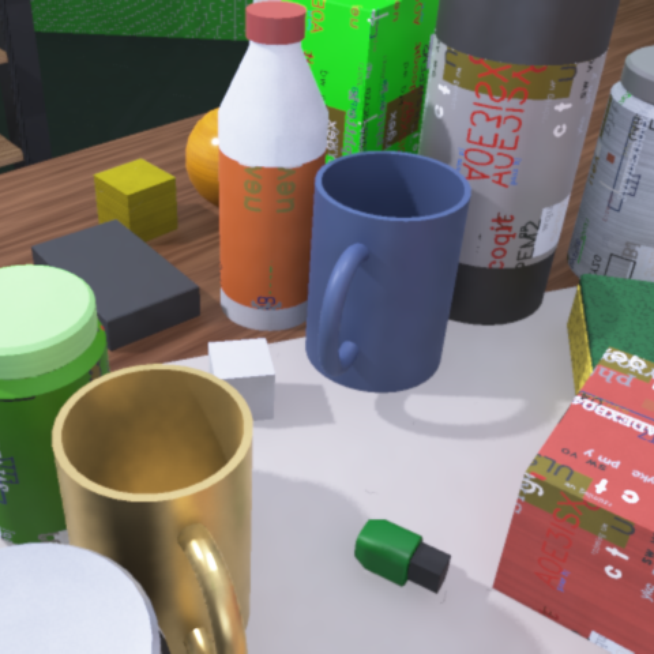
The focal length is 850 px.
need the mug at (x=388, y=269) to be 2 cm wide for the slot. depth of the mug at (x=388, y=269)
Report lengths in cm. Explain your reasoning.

Actual size ≈ 7.3 cm
Edges: (309, 267), (456, 276)
Apparent size = √((456 - 309)² + (276 - 267)²) = 147 px
Depth = focal length × actual size / apparent size = 850 × 7.3 / 147 = 42.2 cm
